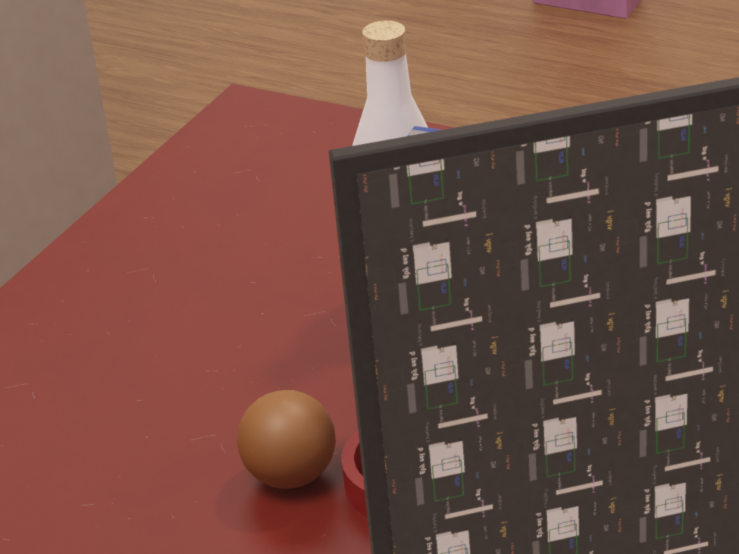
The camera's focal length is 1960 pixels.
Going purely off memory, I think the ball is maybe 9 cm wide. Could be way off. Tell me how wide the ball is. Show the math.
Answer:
Depth ≈ 131.2 cm
Endpoints: (237, 439), (335, 439)
Apparent span = 335 - 237 = 98 px
True span = depth × apparent span / focal length = 131.2 × 98 / 1960 = 6.6 cm
